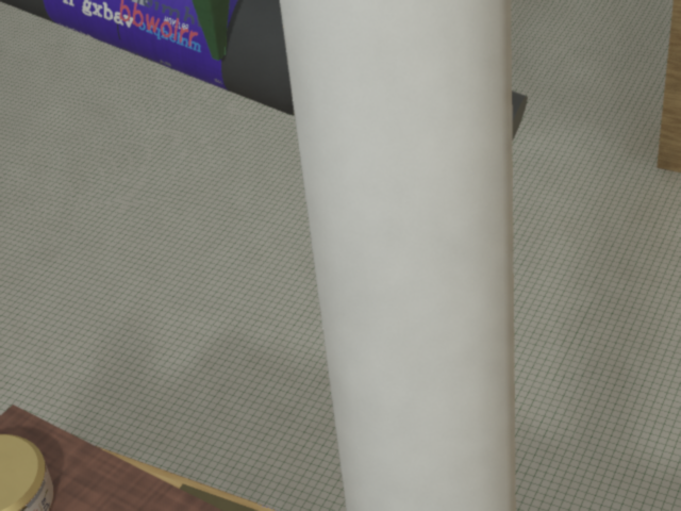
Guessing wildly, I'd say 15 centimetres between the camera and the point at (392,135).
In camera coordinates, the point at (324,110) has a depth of 31.8 centimetres.
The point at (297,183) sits 263.3 centimetres from the camera.
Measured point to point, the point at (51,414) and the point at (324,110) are 193.1 centimetres apart.
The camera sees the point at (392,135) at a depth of 31.5 centimetres.
